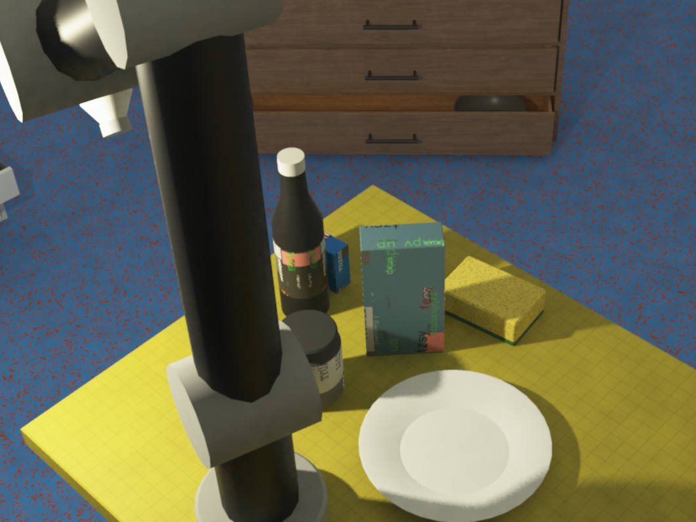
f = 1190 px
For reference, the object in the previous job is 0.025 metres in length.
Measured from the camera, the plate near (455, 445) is 1.288 metres away.
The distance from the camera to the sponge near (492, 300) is 1.4 metres.
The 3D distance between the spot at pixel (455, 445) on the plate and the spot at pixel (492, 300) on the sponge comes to 0.198 metres.
